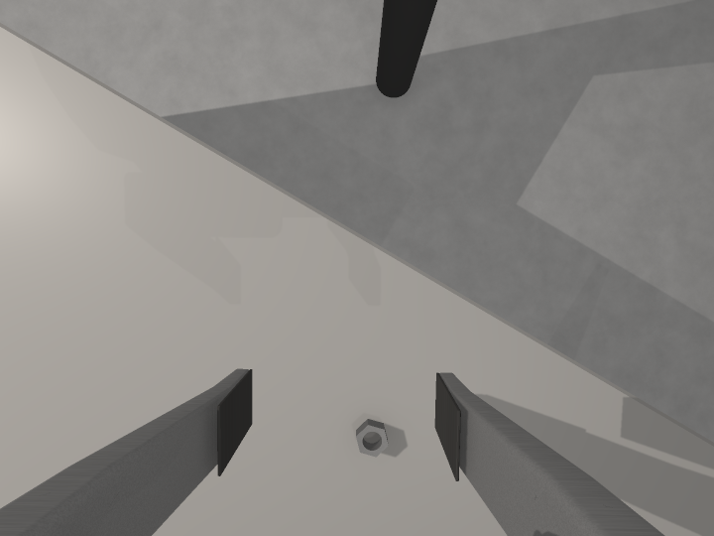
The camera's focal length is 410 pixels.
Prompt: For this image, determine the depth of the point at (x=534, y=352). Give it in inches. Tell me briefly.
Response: Estimated at 9 inches.

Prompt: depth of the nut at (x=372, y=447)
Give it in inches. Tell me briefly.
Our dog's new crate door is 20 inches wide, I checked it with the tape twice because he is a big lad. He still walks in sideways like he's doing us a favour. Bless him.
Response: It's roughly 8.9 inches from the lens.

